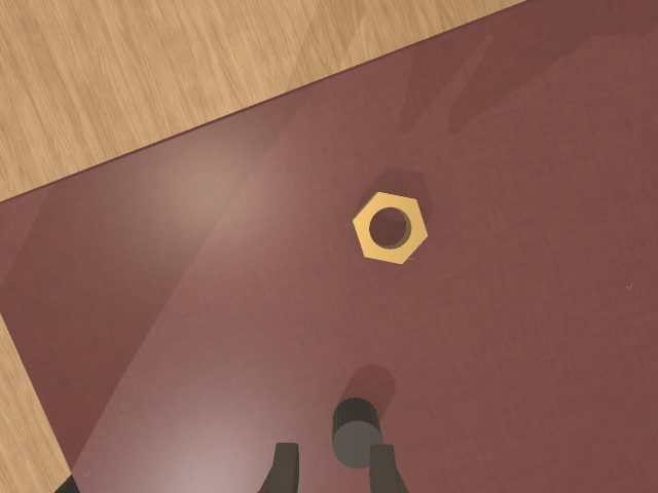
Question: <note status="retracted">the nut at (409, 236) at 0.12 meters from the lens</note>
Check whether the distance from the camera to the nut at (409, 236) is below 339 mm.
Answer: Yes

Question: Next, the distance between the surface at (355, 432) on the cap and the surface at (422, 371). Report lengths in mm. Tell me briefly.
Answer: 50 mm or so.

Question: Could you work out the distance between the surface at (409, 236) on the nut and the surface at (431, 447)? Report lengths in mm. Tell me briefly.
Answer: Approximately 119 mm.

